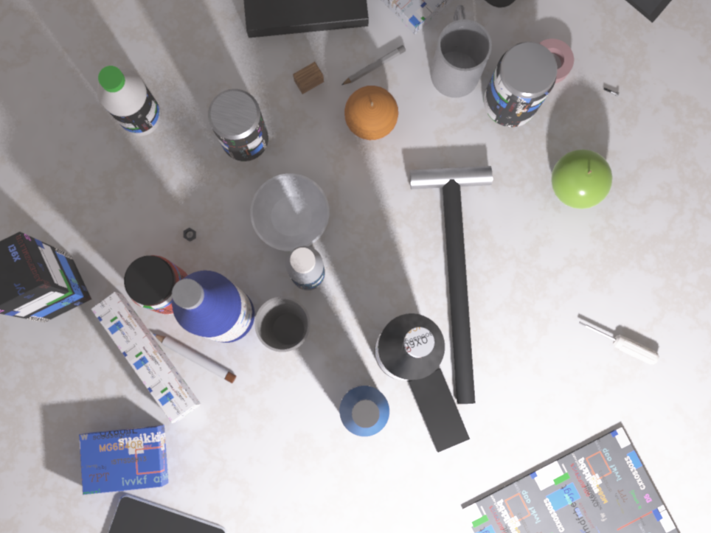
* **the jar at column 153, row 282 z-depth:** 109.8 centimeters
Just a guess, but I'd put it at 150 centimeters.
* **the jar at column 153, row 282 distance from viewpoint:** 109.8 centimeters
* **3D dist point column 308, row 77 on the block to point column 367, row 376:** 41.3 centimeters
